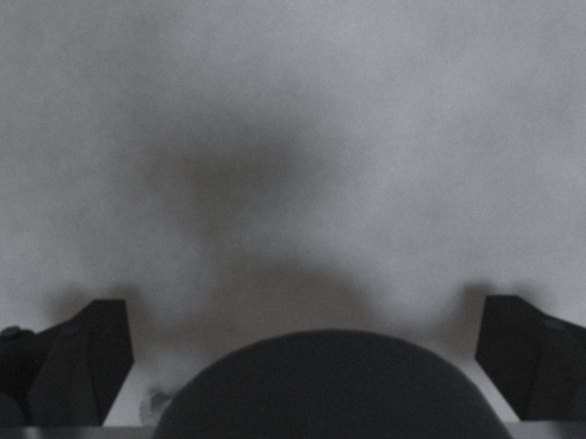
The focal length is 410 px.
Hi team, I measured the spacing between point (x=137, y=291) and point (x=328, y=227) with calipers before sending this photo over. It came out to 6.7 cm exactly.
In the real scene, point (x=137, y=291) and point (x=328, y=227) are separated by 6.7 cm, point to point.
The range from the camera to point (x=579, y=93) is 12.1 cm.
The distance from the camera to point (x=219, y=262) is 13.2 cm.
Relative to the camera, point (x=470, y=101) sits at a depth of 12 cm.
